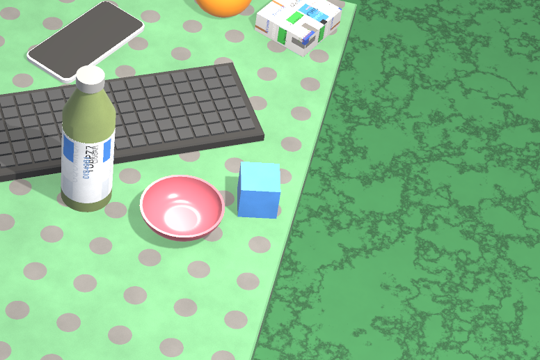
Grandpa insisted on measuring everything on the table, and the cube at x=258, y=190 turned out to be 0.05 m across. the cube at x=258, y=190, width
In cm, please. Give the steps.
True size = 5.0 cm (given)
So the width is 5.0 cm.
